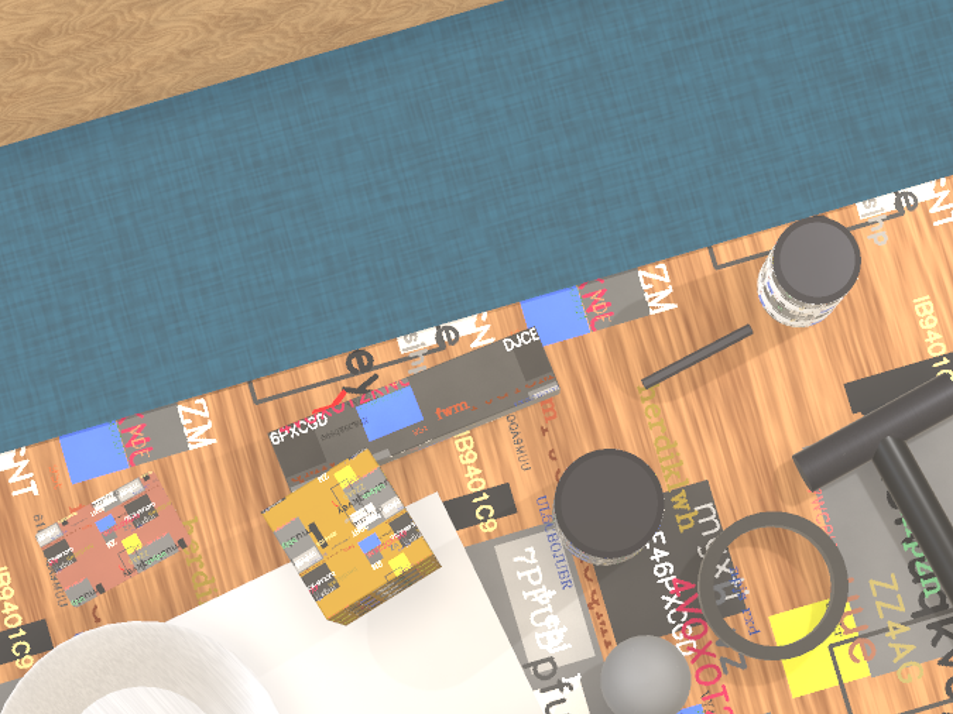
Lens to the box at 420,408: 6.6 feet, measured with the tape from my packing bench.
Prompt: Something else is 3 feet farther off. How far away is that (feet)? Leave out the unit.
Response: 9.6

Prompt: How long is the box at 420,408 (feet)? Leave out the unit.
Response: 0.6

